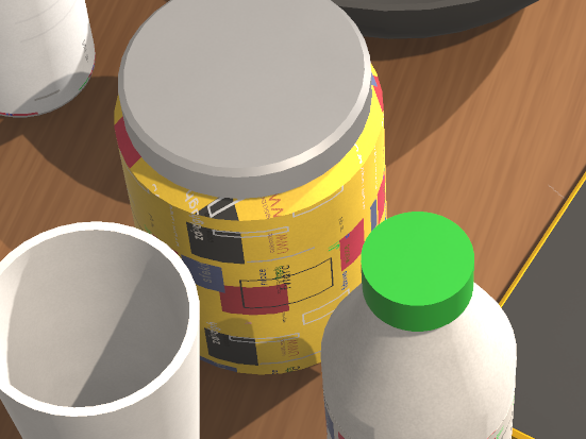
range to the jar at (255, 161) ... 621 millimeters.
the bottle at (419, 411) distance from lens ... 572 millimeters.
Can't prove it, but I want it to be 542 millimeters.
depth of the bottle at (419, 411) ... 572 millimeters.
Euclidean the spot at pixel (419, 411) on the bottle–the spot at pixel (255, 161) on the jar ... 97 millimeters.
